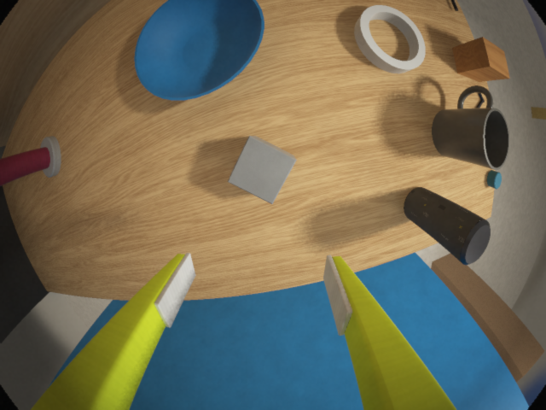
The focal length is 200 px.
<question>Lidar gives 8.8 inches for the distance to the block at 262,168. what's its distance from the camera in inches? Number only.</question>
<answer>8.8</answer>
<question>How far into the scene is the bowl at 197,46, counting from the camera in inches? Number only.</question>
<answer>8.6</answer>
